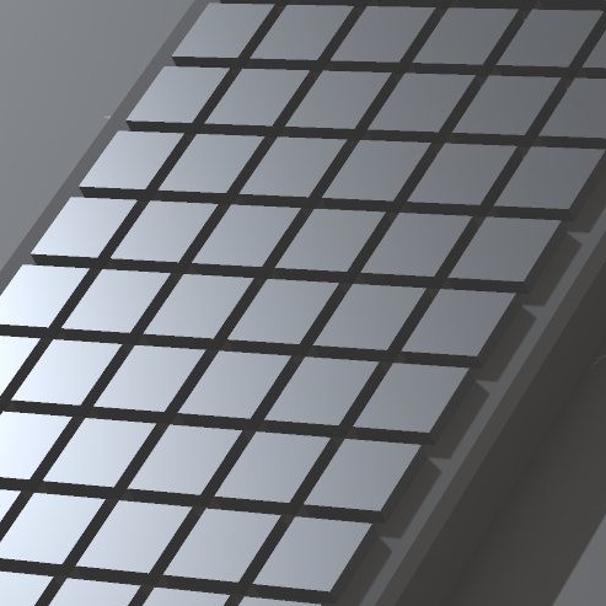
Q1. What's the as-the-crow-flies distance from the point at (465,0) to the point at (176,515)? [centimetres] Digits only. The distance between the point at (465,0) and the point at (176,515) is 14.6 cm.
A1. 14.6

